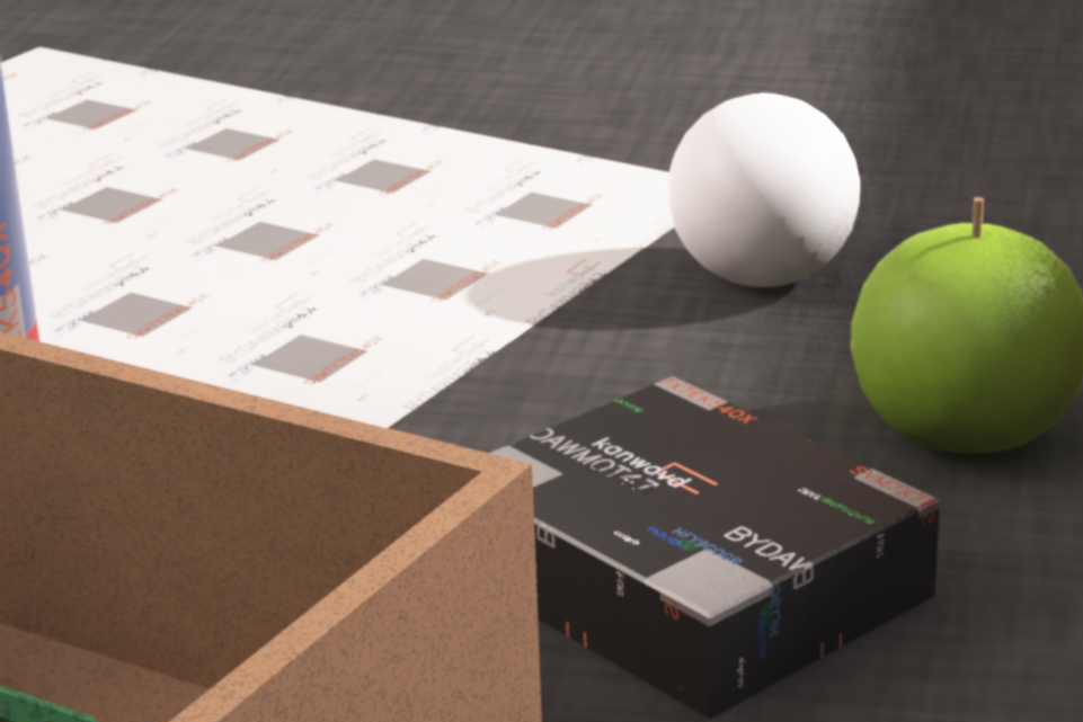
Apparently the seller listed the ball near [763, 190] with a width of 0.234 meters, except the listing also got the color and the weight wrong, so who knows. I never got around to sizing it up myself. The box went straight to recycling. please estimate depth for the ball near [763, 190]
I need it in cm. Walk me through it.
True size ≈ 5.5 cm
Edges: (668, 190), (858, 190)
Apparent size = 858 - 668 = 190 px
Focal length ≈ 2440 px
Distance from the camera = focal length × true size / apparent size = 2440 × 5.5 / 190 = 70.6 cm
